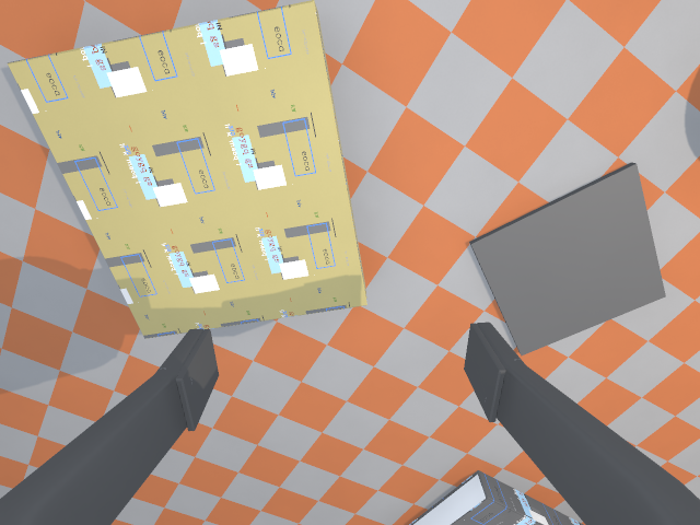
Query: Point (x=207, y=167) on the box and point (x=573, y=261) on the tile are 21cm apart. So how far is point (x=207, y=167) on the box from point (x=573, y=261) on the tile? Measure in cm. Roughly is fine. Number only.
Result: 21
